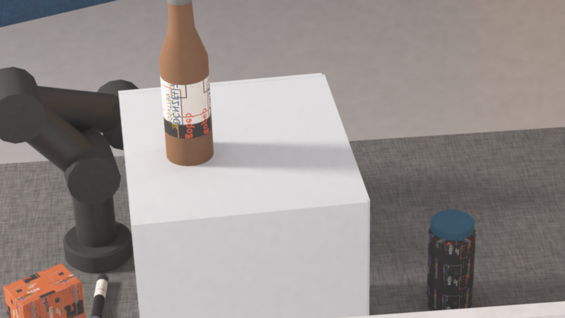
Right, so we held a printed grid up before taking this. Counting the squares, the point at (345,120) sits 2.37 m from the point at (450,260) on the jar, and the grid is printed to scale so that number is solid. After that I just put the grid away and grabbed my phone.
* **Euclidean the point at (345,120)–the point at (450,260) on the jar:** 2.37 m.
